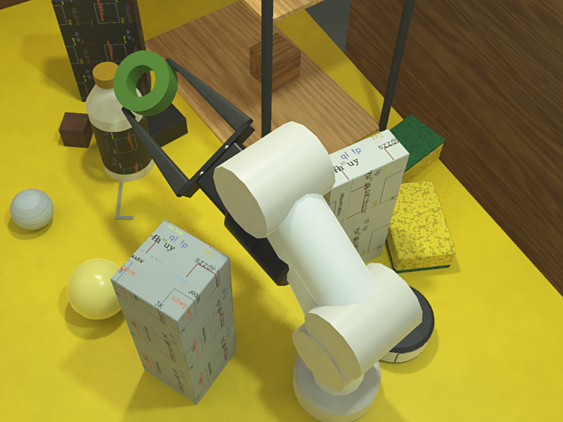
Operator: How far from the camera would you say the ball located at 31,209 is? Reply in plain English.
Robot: The distance from the camera to the ball located at 31,209 is 78.8 cm.
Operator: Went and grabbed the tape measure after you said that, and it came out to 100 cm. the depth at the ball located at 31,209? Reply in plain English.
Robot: The z-distance from the camera to the ball located at 31,209 is 100 cm.
